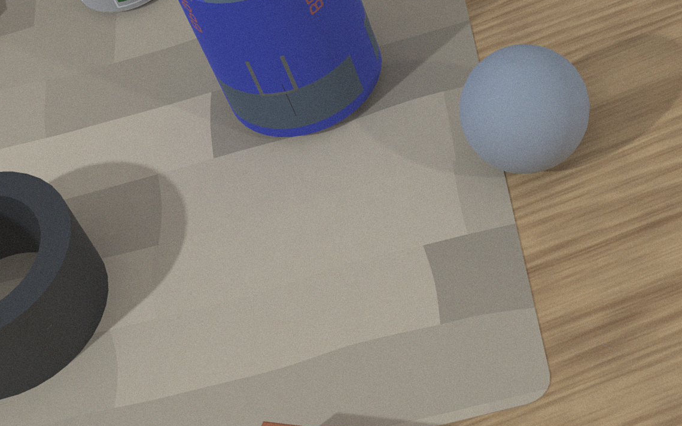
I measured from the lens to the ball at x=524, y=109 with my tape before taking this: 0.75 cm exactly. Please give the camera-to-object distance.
0.75 cm can't be right. It looks like about 0.75 m.
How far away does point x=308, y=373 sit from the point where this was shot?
around 0.75 m
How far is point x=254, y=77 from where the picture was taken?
around 0.81 m
